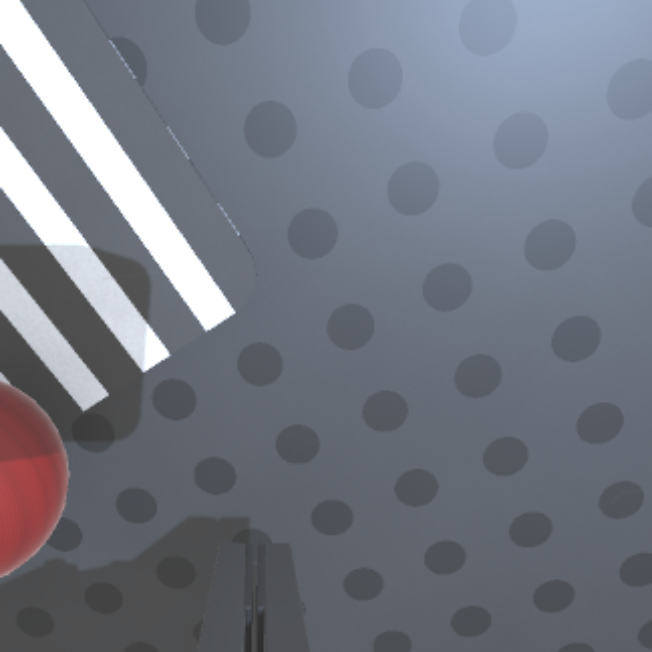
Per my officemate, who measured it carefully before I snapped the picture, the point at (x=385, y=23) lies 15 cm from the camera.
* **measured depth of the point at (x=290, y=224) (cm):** 16
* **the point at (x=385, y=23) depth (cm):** 15
